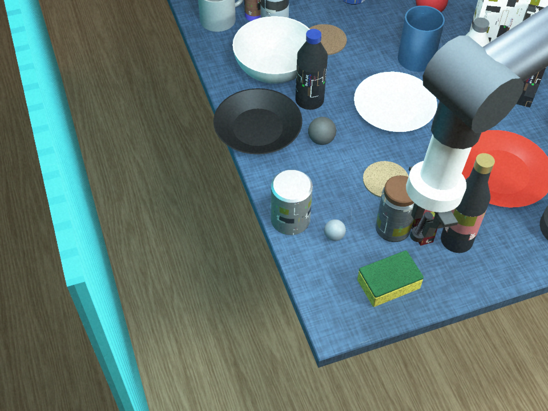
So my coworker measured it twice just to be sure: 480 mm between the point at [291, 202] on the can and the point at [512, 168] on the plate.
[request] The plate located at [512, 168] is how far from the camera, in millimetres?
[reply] 1512 mm
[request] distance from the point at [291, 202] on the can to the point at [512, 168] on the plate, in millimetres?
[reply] 480 mm
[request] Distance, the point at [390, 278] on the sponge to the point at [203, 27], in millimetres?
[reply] 780 mm
